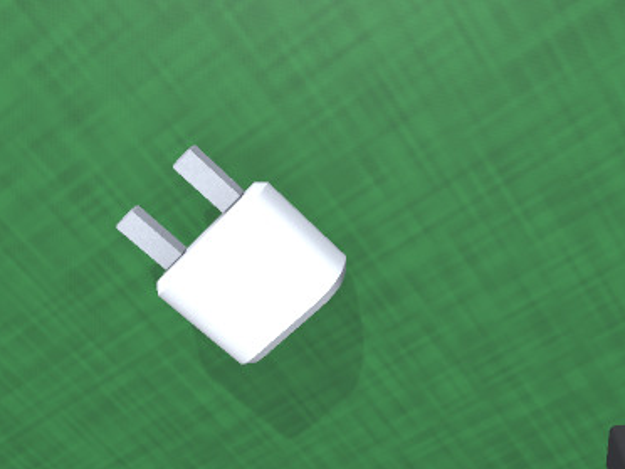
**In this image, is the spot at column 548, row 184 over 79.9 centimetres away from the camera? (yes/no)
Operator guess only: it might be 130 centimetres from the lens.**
No

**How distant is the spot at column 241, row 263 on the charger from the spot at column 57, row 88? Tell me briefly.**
The distance is about 6.3 centimetres.

